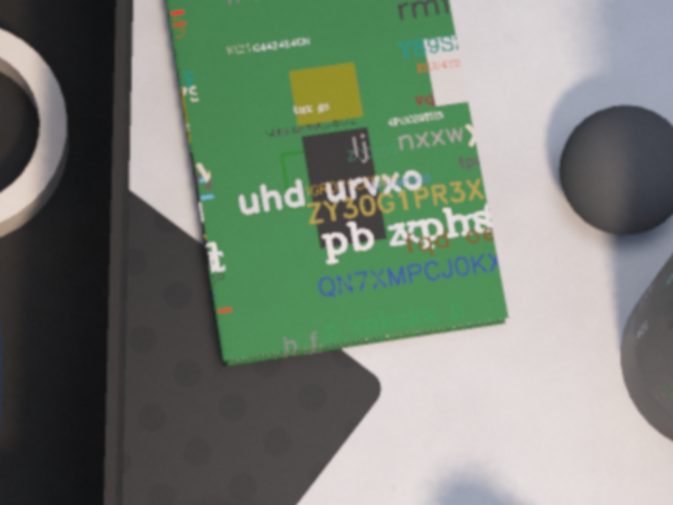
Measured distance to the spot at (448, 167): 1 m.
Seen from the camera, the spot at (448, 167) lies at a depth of 1 m.
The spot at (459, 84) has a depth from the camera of 1 m.
